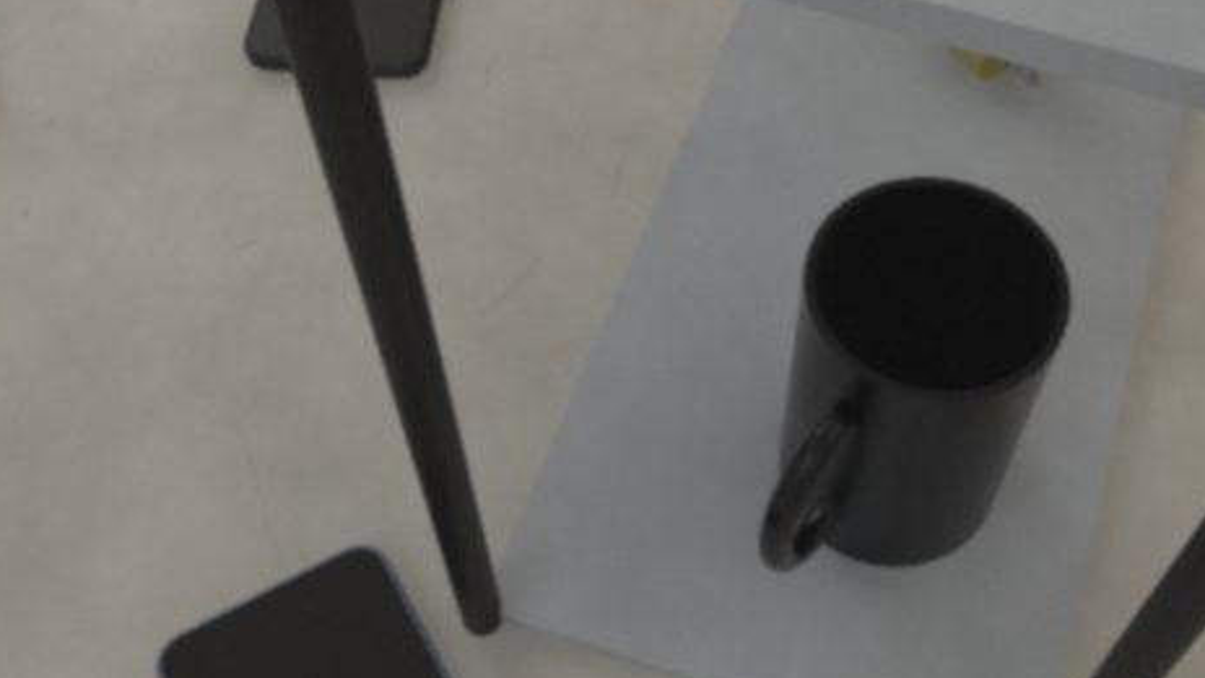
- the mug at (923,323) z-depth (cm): 51
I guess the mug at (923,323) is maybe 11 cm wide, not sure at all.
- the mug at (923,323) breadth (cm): 7
